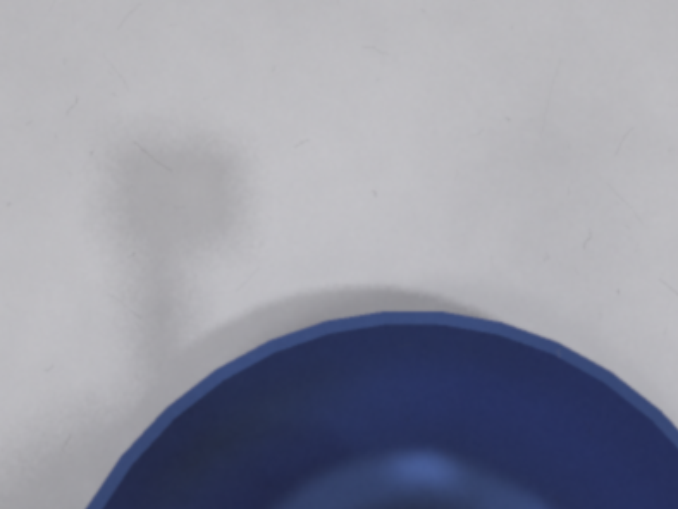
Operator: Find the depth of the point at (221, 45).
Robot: 259 mm
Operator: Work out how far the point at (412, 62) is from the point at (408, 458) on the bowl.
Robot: 128 mm
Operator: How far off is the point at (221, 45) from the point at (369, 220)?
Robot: 79 mm
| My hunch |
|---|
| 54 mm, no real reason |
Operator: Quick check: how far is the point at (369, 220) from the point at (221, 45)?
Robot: 79 mm
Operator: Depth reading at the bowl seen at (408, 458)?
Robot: 203 mm
